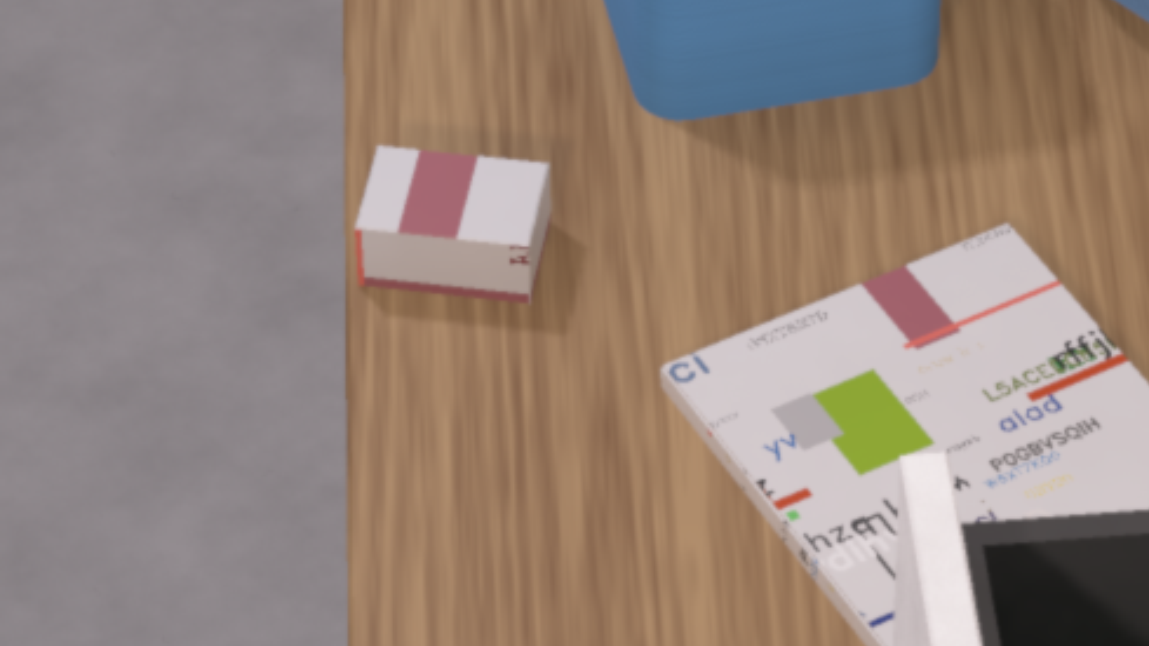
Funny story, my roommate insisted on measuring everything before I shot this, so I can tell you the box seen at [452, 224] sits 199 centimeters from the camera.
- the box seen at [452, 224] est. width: 7 centimeters.
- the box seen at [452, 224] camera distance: 199 centimeters.
